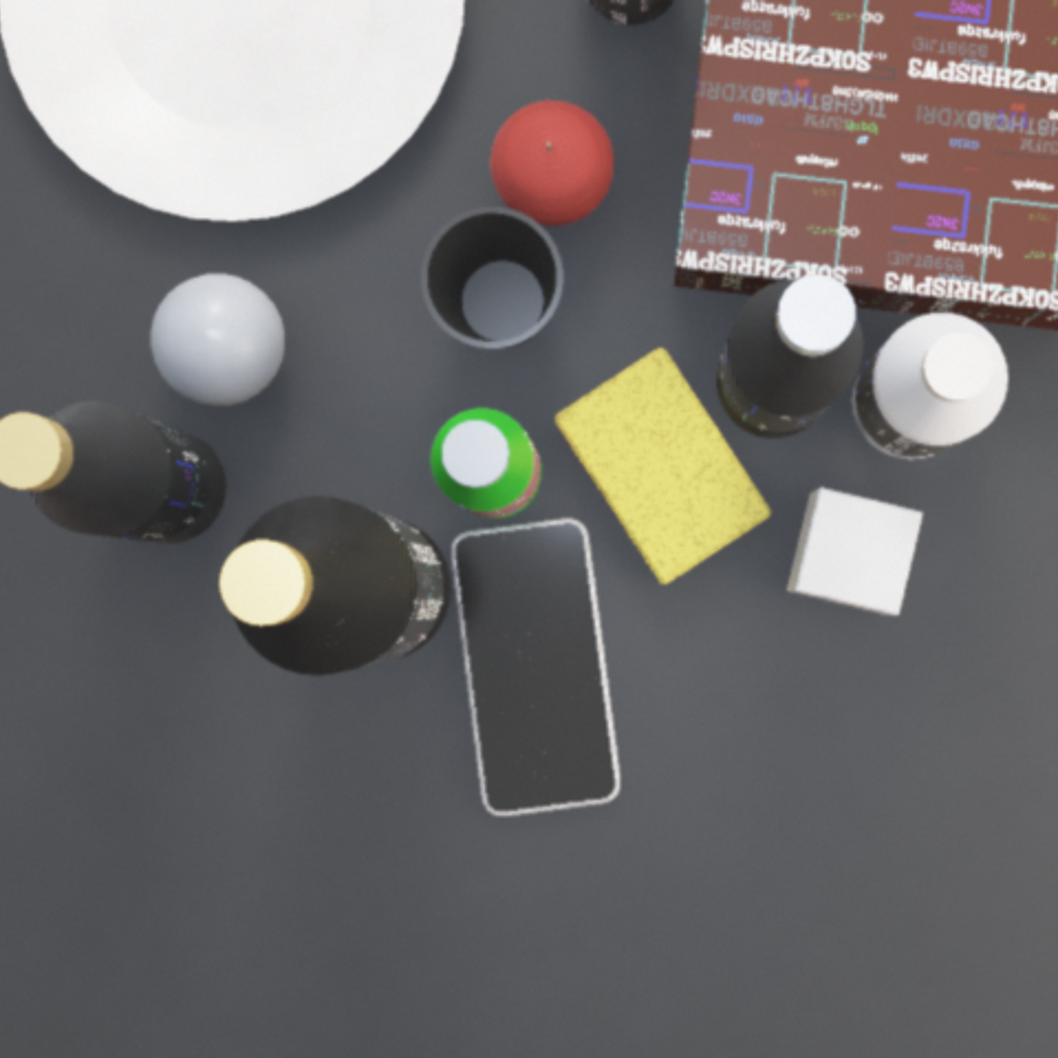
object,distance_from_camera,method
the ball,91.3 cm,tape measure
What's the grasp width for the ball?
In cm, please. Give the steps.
Distance from the camera ≈ 91.3 cm (your figure)
Edges: (153, 339), (283, 339)
Apparent span = 283 - 153 = 130 px
Focal length ≈ 1830 px
True span = distance from the camera × apparent span / focal length = 91.3 × 130 / 1830 = 6.5 cm
